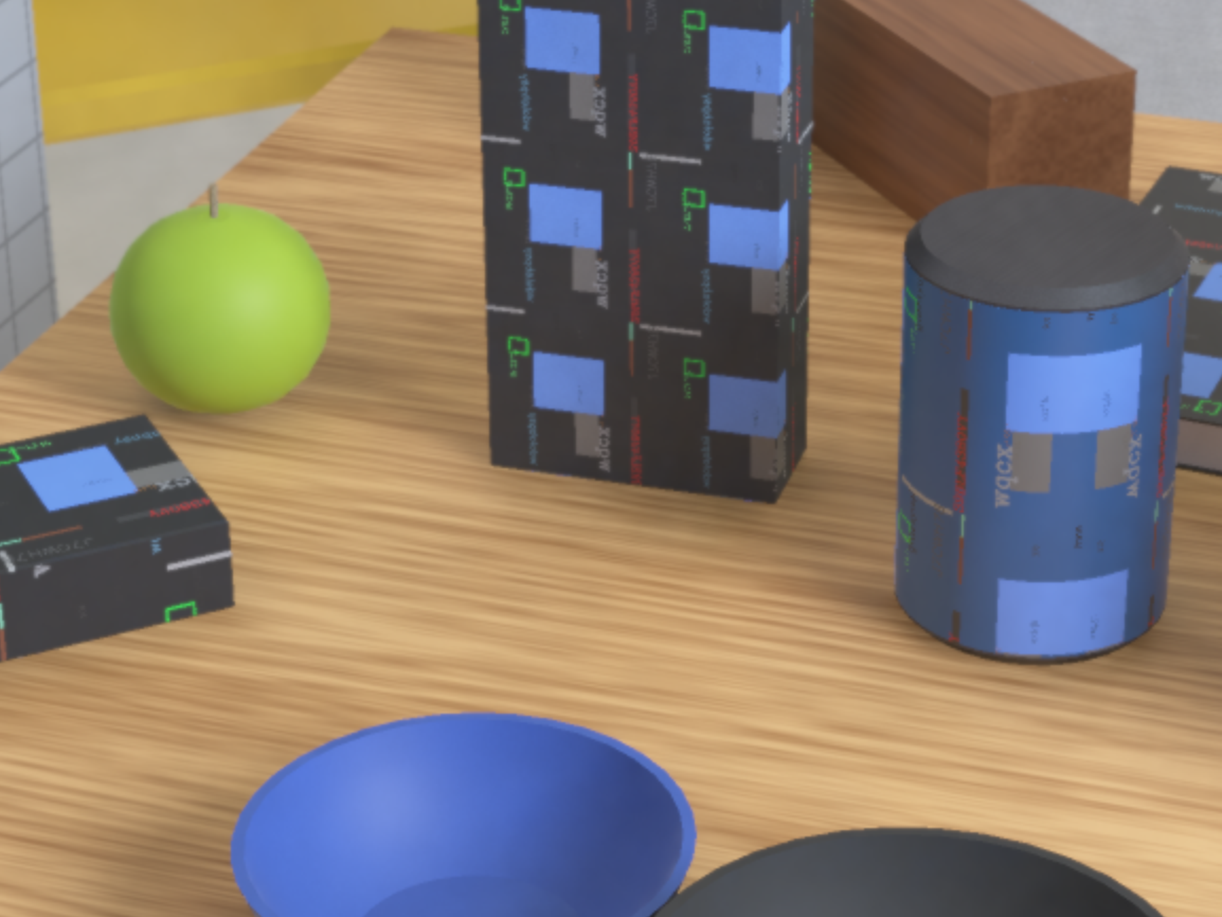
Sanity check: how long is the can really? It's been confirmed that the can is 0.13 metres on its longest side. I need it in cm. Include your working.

Actual span ≈ 13.0 cm (from the question)
No estimate is needed, so the answer is 13.0 cm.
